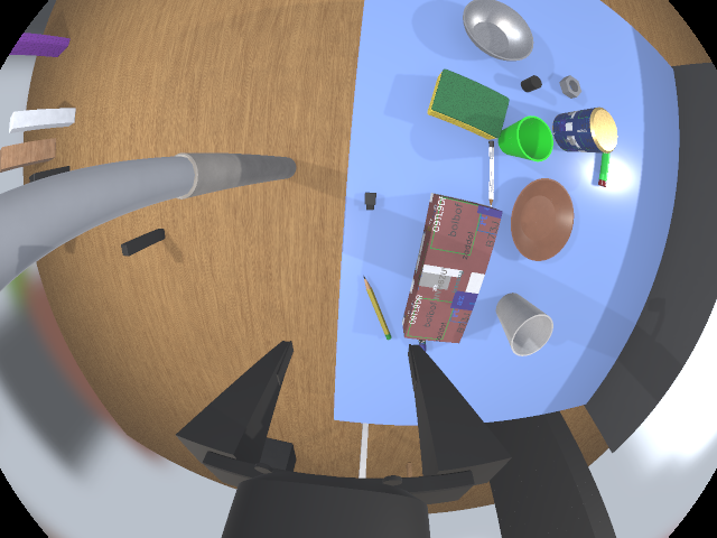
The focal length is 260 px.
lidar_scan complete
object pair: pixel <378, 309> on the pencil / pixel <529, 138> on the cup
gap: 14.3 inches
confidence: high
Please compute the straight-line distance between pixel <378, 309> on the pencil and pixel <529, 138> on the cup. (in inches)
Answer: 14.3 inches
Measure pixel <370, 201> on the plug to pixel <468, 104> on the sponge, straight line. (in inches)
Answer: 7.7 inches
